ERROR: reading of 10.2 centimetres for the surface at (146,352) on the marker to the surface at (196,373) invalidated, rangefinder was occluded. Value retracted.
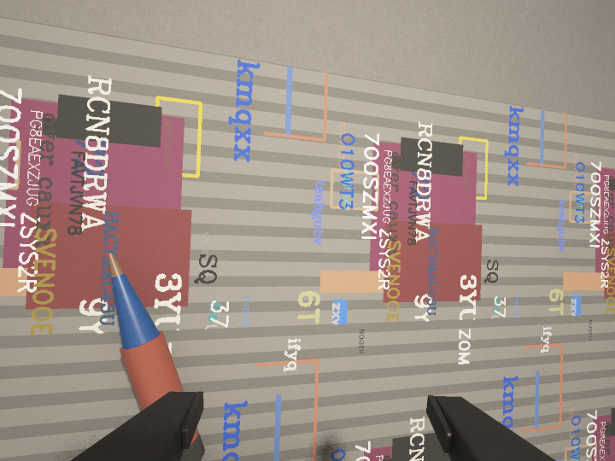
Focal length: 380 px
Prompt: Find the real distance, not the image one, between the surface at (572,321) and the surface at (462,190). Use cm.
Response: Straight line: 11.5 centimetres.

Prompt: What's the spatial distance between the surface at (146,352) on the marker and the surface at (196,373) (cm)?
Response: 3.1 centimetres or so.

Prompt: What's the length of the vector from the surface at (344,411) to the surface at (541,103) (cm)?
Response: I get 126 centimetres.

